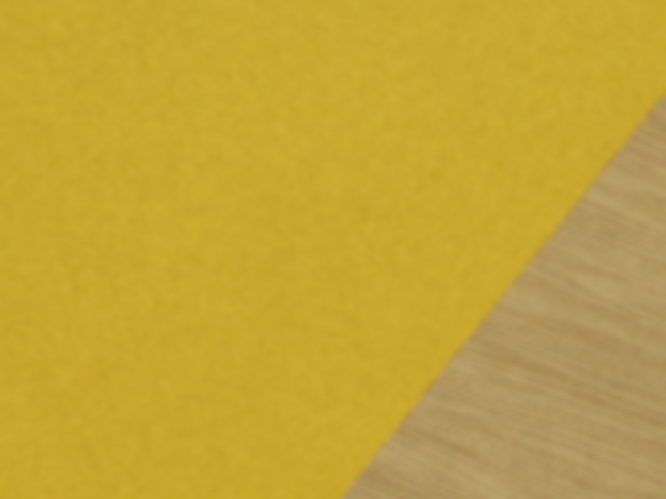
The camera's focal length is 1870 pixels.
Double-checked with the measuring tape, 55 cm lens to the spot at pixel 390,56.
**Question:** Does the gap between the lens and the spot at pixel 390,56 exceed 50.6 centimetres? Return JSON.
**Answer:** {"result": true}

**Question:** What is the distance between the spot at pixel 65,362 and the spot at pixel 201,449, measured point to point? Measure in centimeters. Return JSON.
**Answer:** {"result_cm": 6.2}

